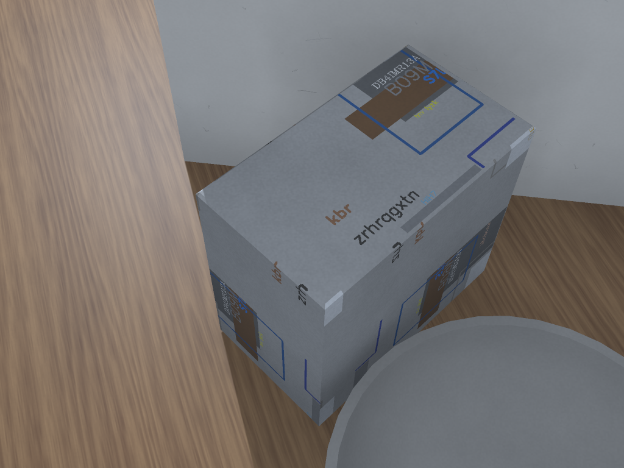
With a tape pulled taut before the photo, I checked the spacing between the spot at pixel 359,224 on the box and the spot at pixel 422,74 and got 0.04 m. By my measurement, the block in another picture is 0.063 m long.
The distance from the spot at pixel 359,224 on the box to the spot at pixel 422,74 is 0.04 m.
